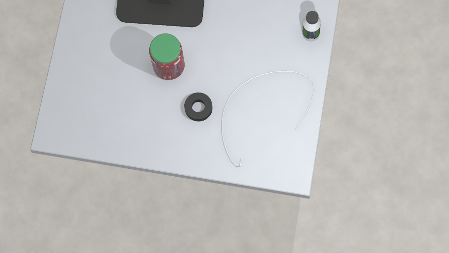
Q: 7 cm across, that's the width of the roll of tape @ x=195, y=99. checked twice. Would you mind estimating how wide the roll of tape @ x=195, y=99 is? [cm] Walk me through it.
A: Real span: about 7.0 cm (from the question)
Answer: 7.0 cm
